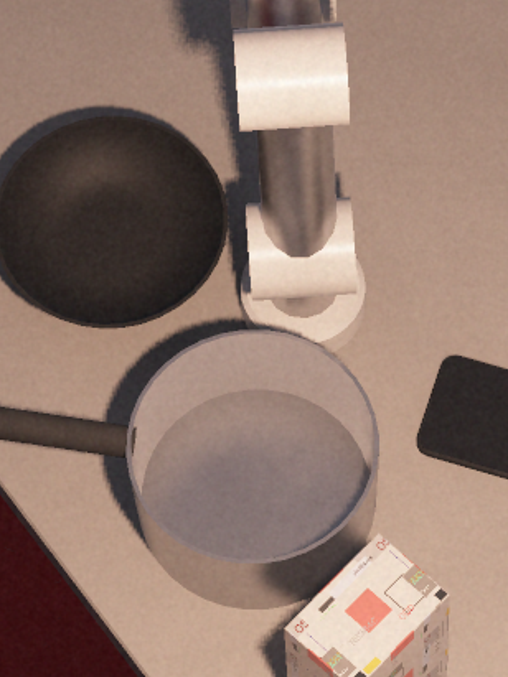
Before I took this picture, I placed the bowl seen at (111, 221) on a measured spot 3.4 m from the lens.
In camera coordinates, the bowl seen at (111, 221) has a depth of 3.4 m.
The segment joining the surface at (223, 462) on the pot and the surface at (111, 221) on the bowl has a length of 0.22 m.
